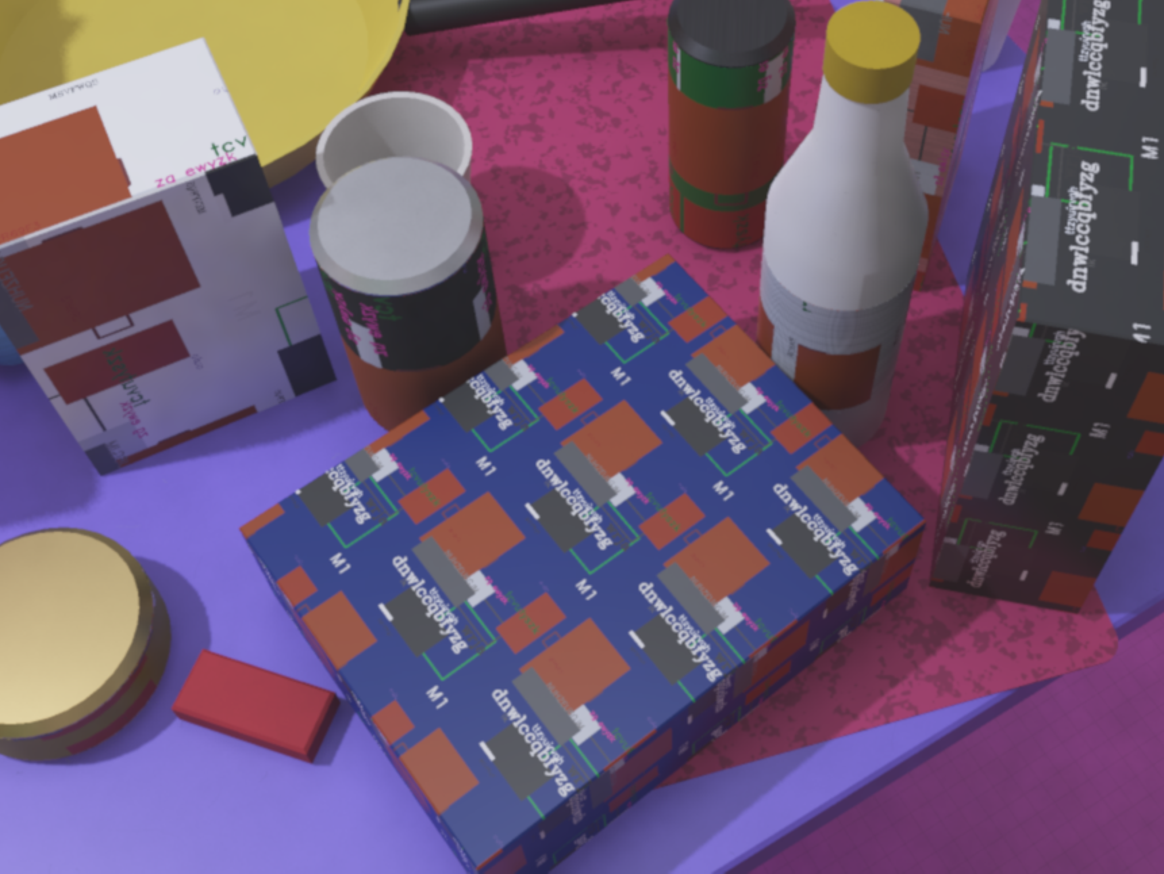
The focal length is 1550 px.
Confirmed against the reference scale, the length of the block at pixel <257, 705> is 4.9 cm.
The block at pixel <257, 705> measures 2.3 cm across.
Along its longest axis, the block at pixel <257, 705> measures 4.9 cm.
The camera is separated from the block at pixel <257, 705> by 49.5 cm.
